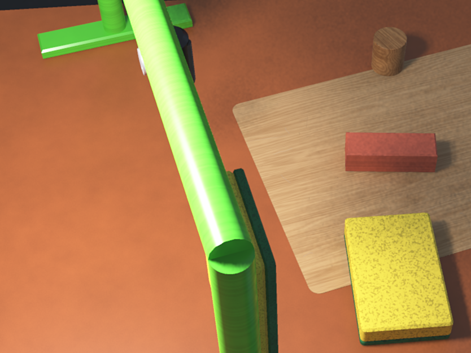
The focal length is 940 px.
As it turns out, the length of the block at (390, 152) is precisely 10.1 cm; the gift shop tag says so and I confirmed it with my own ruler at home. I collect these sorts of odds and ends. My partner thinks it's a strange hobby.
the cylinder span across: 3.9 cm
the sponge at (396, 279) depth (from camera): 93.5 cm
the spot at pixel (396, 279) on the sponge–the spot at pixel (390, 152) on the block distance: 16.8 cm
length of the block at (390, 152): 10.1 cm
